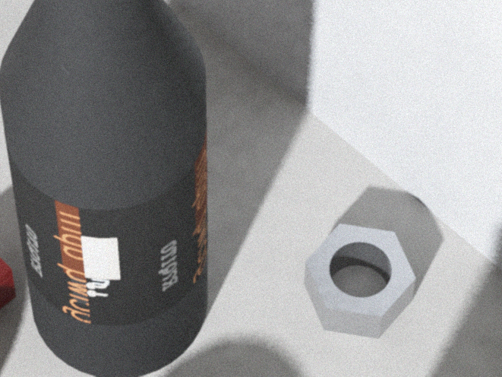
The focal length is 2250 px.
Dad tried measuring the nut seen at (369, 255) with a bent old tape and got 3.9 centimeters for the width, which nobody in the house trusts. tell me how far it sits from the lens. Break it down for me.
Real span ≈ 3.7 cm
Opposite edges: (304, 272), (413, 289)
Span in the image = sqrt((413 - 304)^2 + (289 - 272)^2) = 110 px
Depth = focal length * real span / span in the image = 2250 * 3.7 / 110 = 75.7 cm
